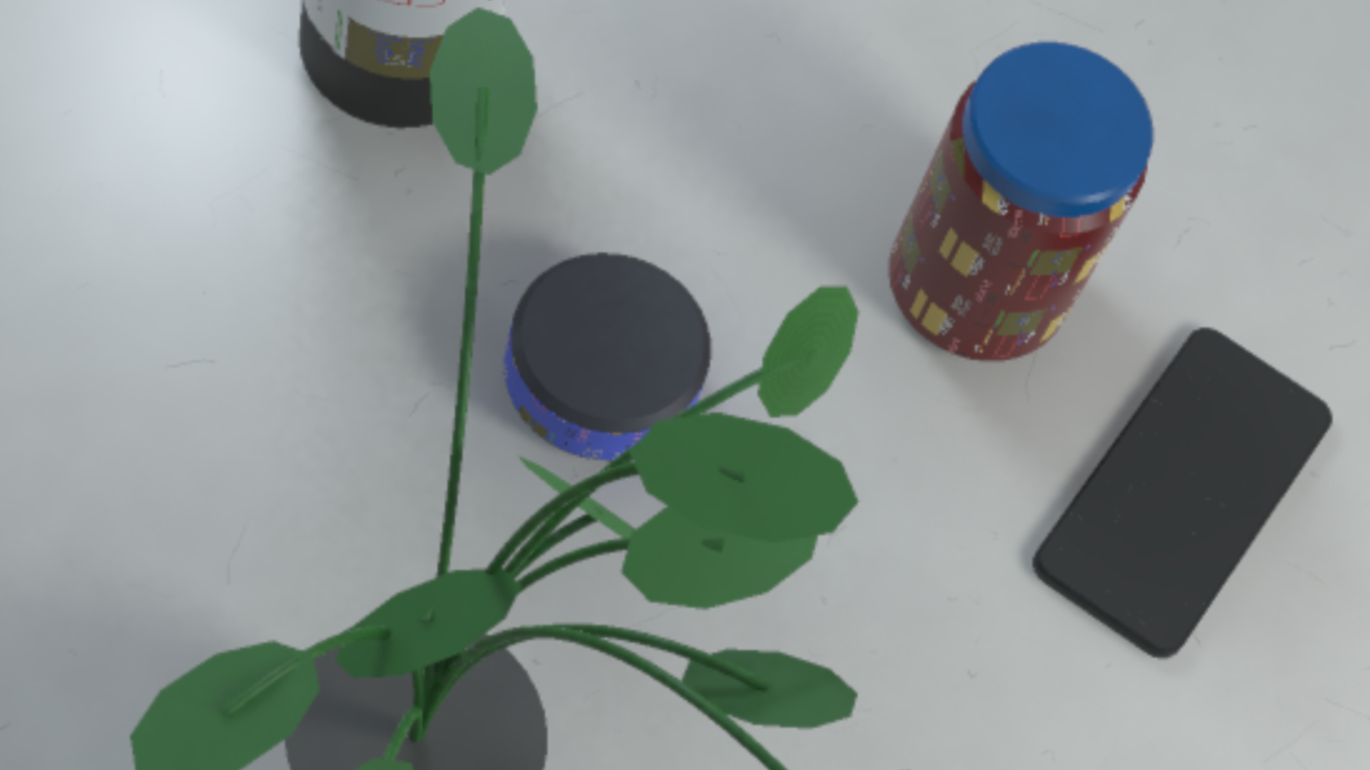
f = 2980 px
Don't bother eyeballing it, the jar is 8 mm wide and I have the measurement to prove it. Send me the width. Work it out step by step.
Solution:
8 mm can't be right, so I'll go by the picture.
Depth ≈ 121.3 cm
Edge pixels: (932, 158), (1107, 245)
Span in pixels = √((1107 − 932)² + (245 − 158)²) = 195 px
Physical span = depth × span in pixels ÷ focal length = 121.3 × 195 ÷ 2980 = 7.9 cm
